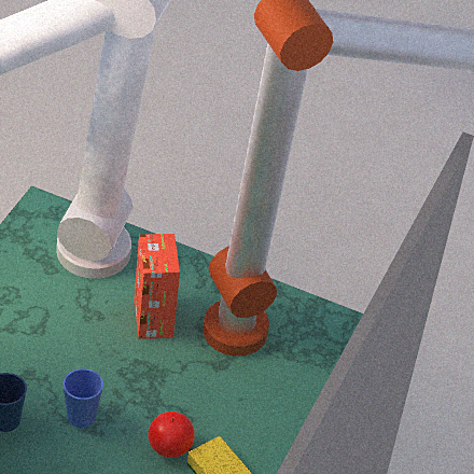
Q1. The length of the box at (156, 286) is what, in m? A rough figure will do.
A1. approximately 0.2 meters

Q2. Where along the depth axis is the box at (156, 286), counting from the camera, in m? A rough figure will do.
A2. approximately 3 meters

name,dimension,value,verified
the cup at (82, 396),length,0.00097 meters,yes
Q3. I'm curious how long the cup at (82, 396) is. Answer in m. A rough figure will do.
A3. About 0.1 meters, going by the photo. Is 0.00097 meters a typo?

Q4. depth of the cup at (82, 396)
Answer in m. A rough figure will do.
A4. approximately 3 meters

